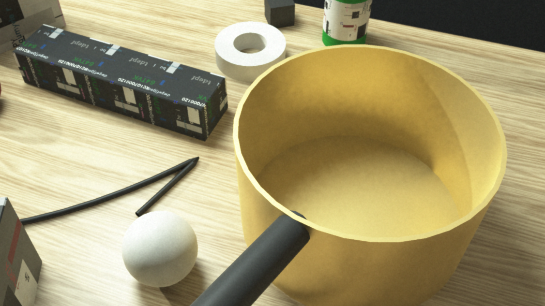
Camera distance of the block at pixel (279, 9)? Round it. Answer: 58 cm
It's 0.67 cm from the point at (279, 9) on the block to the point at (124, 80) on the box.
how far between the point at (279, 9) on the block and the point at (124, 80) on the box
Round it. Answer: That 0.67 cm doesn't fit this picture. I'd estimate 18 cm.
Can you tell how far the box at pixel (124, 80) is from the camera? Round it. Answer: 49 cm
